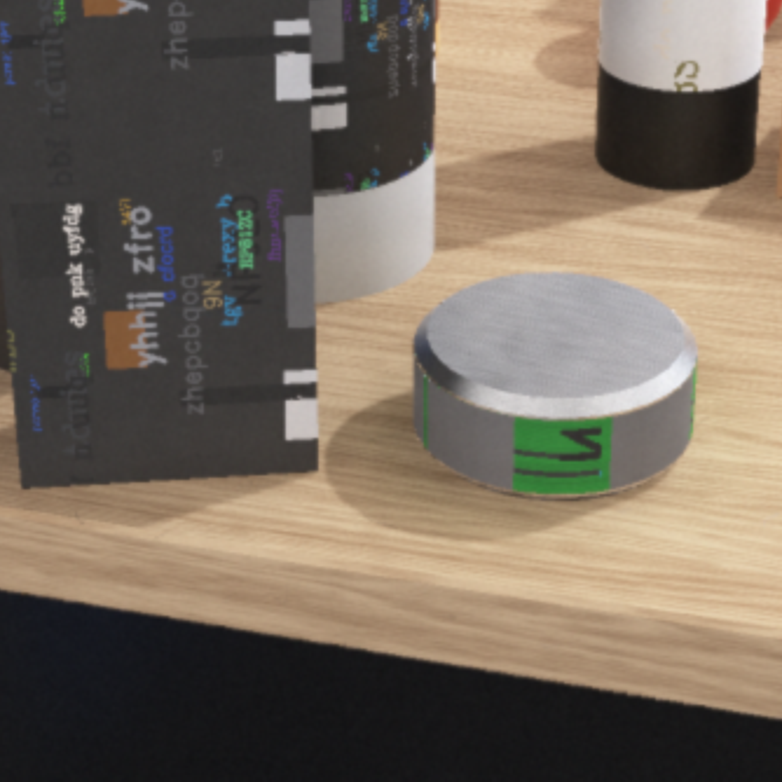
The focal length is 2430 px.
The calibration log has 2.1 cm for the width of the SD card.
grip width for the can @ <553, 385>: 8.2 cm.
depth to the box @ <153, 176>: 67.8 cm.
